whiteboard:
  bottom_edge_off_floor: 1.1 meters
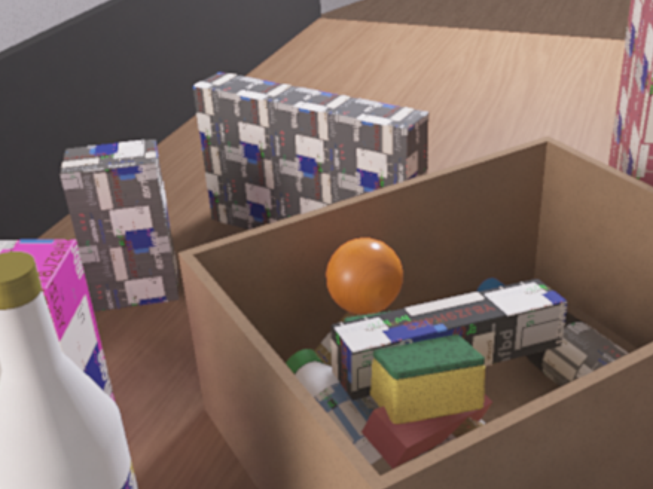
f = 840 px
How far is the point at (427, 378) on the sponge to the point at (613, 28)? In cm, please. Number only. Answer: 400.4
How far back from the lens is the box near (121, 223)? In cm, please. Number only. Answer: 86.8
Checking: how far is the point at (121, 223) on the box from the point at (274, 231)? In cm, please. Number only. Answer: 22.6
